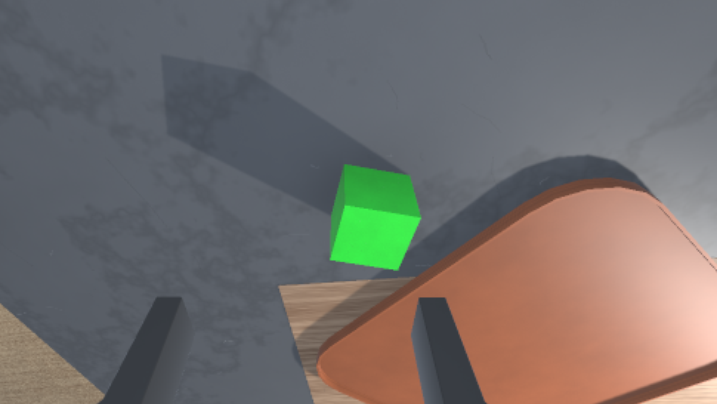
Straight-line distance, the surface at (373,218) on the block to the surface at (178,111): 12.9 centimetres.
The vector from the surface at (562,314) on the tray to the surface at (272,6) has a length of 32.3 centimetres.
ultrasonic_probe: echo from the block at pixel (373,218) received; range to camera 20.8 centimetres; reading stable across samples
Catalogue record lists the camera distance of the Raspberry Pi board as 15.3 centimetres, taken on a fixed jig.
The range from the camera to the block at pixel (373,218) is 20.8 centimetres.
